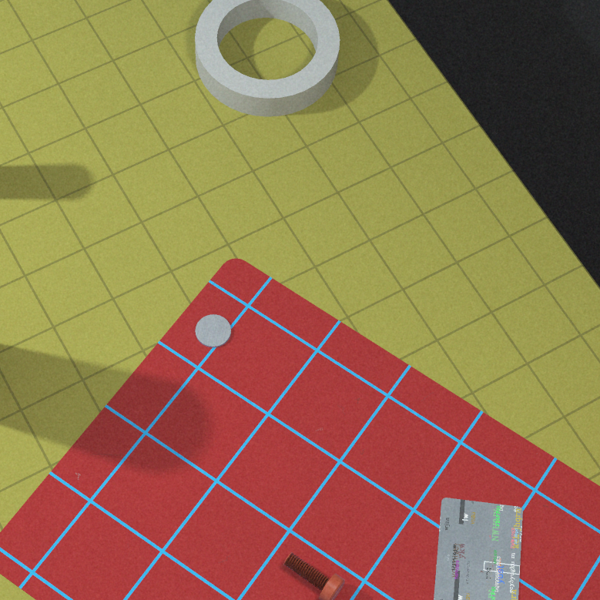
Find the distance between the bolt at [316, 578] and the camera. about 38.4 in
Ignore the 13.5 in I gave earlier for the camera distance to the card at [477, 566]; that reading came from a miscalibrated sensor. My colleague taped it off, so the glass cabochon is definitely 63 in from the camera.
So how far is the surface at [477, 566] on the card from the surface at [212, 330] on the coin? about 9.5 in
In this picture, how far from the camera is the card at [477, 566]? about 39.2 in
